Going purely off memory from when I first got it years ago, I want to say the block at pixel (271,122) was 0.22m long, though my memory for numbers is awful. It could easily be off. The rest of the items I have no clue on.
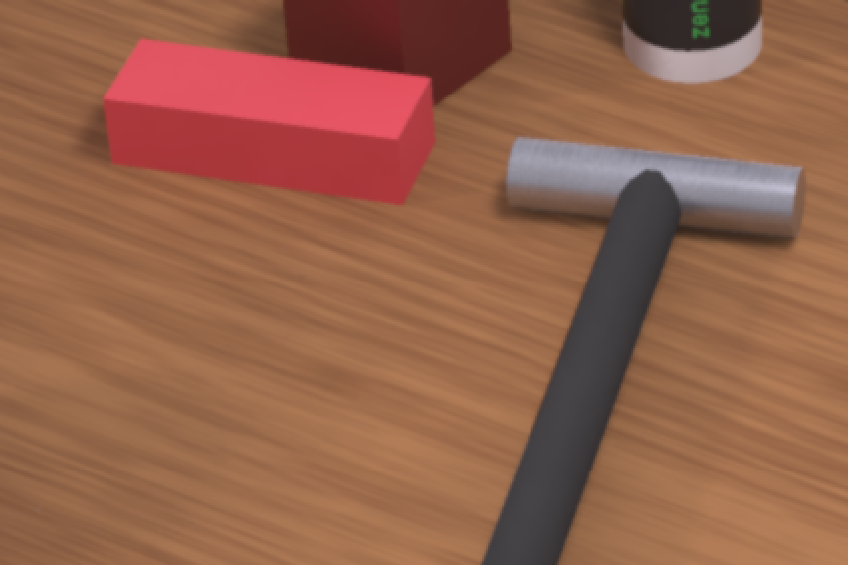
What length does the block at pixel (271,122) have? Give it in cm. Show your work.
Depth ≈ 167.2 cm
Opposite edges: (106, 97), (435, 144)
Size in pixels = √((435 - 106)² + (144 - 97)²) = 332 px
Focal length ≈ 4340 px
Physical size = depth × size in pixels / focal length = 167.2 × 332 / 4340 = 12.8 cm
